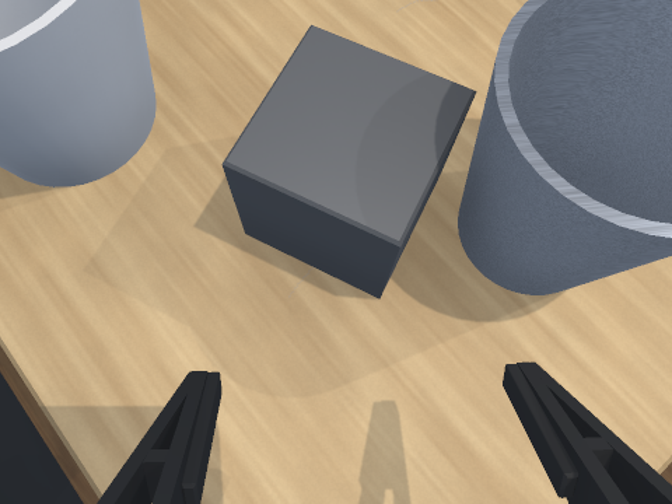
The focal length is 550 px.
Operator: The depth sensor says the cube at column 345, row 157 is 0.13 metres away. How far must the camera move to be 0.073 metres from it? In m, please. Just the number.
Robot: 0.057
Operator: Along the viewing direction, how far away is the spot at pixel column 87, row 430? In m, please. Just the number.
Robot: 0.151
